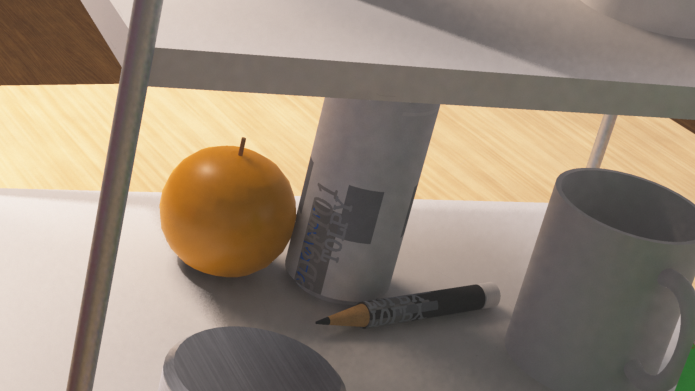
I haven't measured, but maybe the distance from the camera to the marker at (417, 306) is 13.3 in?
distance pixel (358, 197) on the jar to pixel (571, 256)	4.6 in
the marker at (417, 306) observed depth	30.4 in
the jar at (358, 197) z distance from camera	29.3 in
